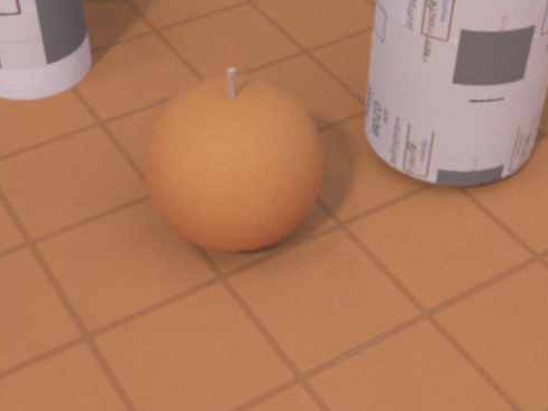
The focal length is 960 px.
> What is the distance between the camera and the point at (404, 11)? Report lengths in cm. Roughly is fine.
about 31 centimetres
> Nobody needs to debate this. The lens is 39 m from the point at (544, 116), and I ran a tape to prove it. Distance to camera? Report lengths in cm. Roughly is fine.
I think there's been a mix-up: it looks like 39 centimetres, not 39 m.
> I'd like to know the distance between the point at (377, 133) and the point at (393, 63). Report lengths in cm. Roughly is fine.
about 3 centimetres
